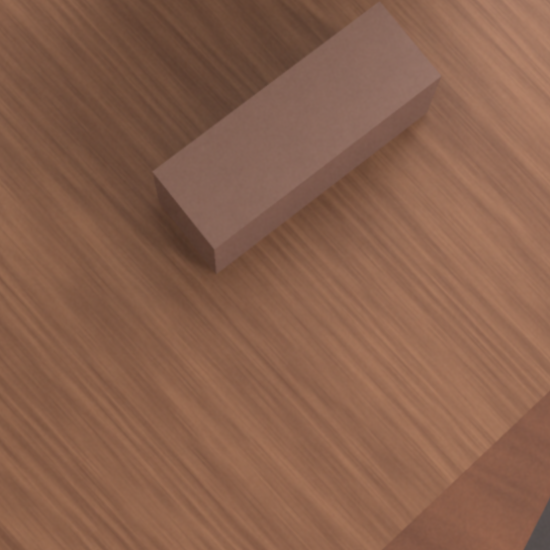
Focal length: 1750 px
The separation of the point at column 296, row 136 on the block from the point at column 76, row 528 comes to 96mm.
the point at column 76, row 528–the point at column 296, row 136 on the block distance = 96mm
